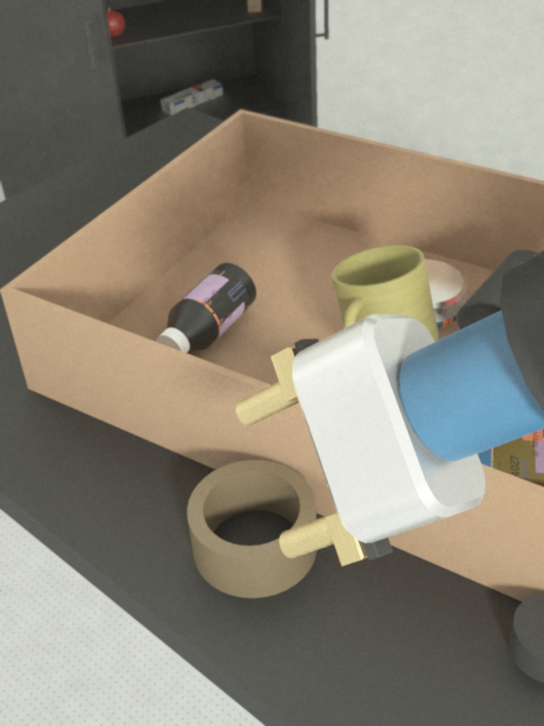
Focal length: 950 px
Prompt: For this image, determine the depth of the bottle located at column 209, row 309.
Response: 932mm

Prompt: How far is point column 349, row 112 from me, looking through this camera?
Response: 3319mm

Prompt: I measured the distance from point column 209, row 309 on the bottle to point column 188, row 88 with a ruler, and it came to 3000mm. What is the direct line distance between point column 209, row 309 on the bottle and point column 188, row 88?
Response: 3000mm

